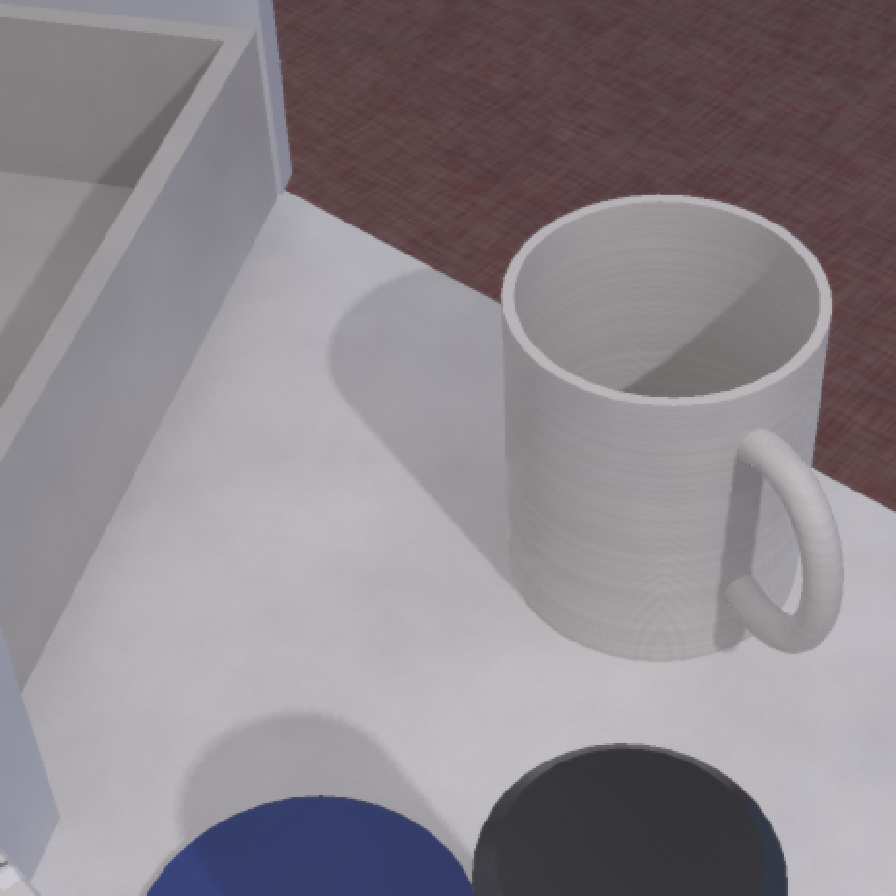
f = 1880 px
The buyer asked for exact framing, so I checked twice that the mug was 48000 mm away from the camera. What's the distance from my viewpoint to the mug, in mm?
That 48000 mm doesn't fit this picture. I'd estimate 465 mm.

